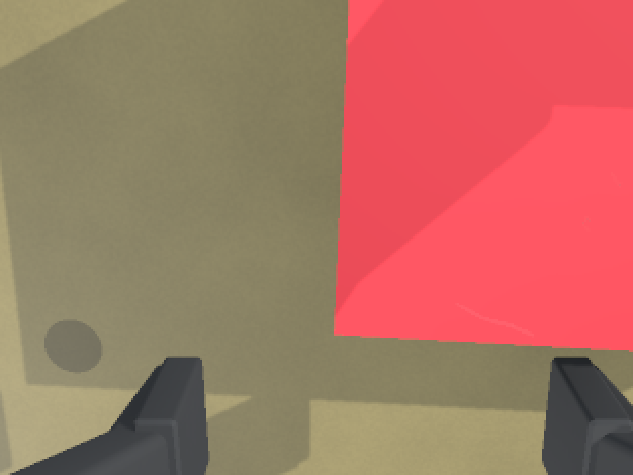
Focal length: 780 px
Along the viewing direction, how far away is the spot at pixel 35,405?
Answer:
15.7 cm
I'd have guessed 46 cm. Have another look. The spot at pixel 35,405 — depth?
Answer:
15.7 cm
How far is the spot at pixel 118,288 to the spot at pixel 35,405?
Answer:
3.2 cm
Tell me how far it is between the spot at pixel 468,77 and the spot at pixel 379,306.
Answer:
2.9 cm
